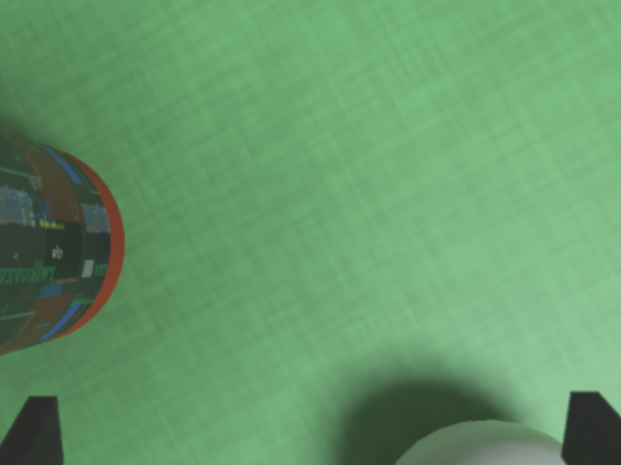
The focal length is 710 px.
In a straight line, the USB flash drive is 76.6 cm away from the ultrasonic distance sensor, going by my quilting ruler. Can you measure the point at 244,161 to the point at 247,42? 3.9 cm.
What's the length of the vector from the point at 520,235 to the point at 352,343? 6.3 cm.
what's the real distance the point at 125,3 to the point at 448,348 15.4 cm.
